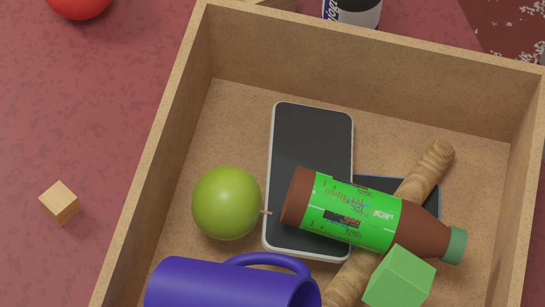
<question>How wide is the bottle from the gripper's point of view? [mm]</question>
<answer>46 millimeters.</answer>
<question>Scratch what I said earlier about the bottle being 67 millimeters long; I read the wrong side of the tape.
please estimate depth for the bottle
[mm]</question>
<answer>785 millimeters.</answer>
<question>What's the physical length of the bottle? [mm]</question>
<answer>147 millimeters.</answer>
